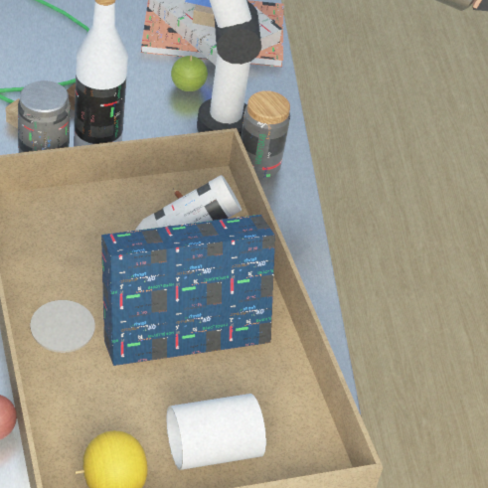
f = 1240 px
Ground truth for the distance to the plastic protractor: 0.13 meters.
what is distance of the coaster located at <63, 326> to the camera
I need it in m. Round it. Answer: The coaster located at <63, 326> sits about 1.7 meters away.
